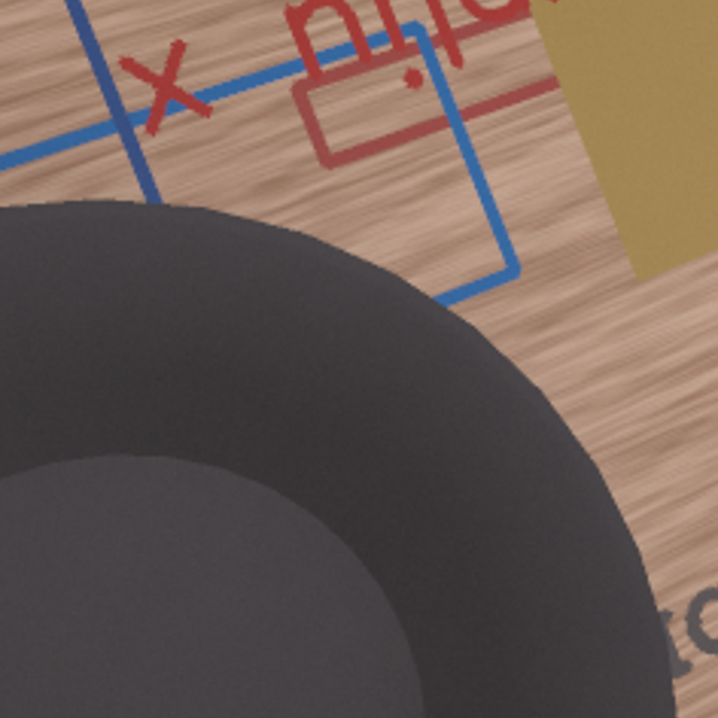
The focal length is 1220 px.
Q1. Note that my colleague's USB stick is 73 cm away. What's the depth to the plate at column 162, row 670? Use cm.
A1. 19.6cm

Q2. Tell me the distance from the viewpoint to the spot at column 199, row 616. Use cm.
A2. 19.7cm

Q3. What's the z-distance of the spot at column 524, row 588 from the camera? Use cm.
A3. 19.6cm

